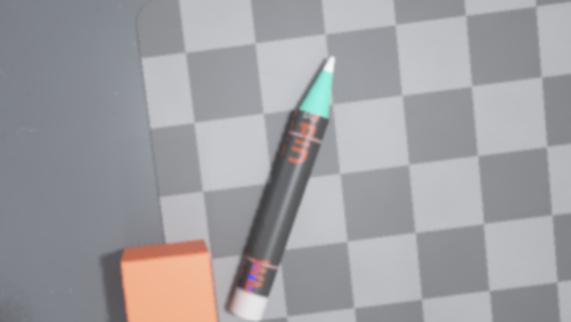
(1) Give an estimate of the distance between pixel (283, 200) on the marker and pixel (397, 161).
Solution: 2.4 inches
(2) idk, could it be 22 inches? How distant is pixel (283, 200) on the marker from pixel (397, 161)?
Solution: 2.4 inches
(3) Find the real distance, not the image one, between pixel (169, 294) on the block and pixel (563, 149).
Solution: 8 inches
